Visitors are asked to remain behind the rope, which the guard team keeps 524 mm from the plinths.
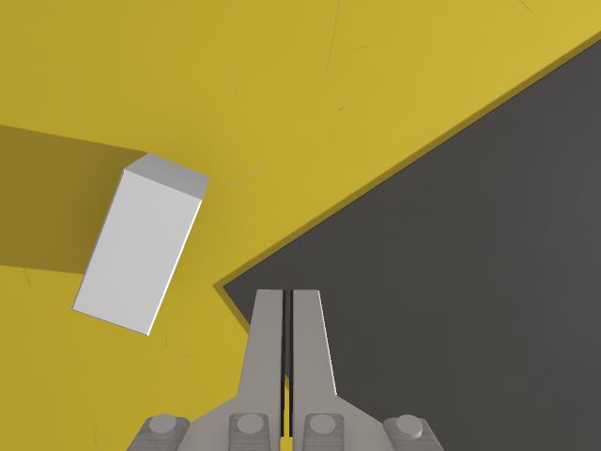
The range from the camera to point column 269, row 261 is 327 mm.
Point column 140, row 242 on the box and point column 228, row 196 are 83 mm apart.
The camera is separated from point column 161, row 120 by 308 mm.
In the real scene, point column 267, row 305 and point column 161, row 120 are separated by 193 mm, point to point.
